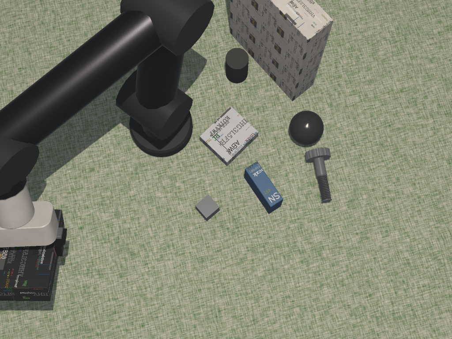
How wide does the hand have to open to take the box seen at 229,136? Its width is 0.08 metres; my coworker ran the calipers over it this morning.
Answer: 0.08 metres
